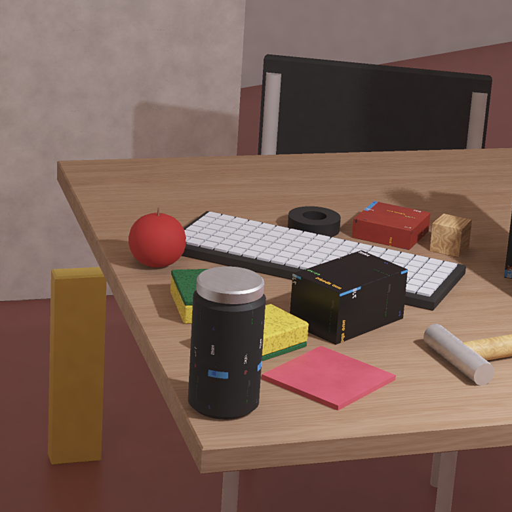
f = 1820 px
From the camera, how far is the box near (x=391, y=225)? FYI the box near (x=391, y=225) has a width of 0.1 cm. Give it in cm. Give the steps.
0.1 cm can't be right, so I'll go by the picture.
Real size ≈ 9.7 cm
Opposite edges: (355, 217), (426, 232)
Apparent size = √((426 − 355)² + (232 − 217)²) = 73 px
Depth = focal length × real size / apparent size = 1820 × 9.7 / 73 = 241.8 cm
